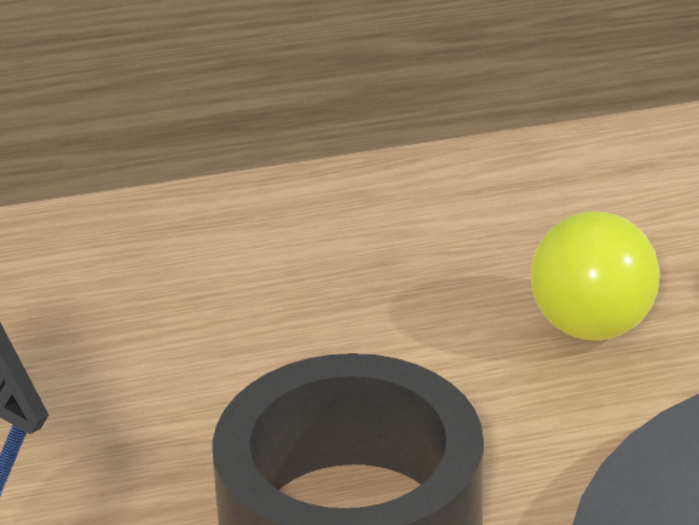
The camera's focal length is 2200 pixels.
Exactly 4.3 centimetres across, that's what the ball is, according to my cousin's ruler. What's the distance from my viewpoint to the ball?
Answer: Depth: 72.9 centimetres.
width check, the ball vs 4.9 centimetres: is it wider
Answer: No
